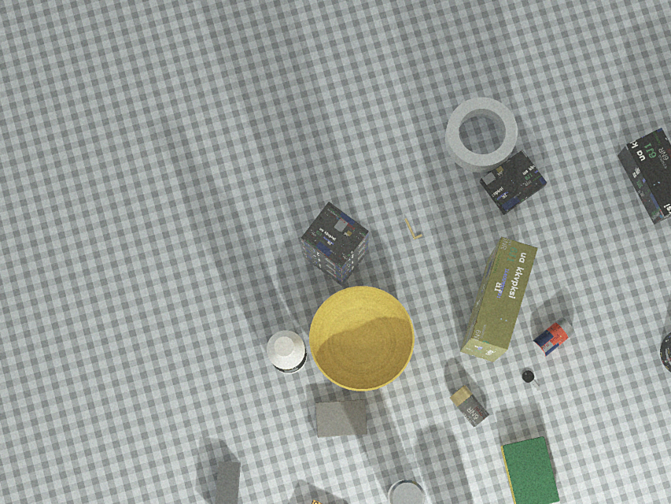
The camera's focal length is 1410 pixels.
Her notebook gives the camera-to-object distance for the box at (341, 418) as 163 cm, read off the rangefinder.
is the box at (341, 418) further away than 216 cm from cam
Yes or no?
no

